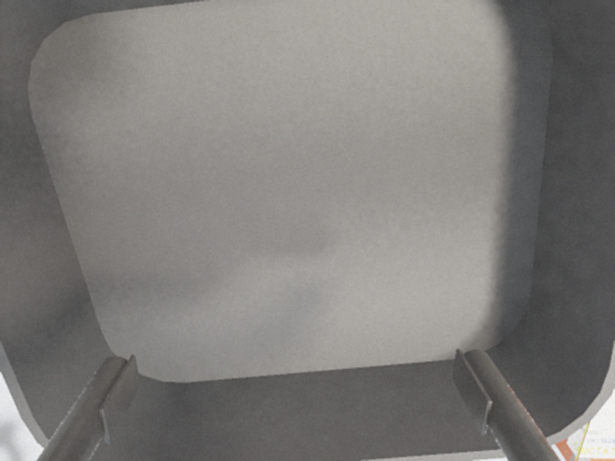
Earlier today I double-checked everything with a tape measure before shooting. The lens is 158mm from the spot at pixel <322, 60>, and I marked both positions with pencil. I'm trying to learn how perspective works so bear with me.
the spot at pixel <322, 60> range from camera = 158mm
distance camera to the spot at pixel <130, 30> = 154mm
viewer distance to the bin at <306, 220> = 180mm
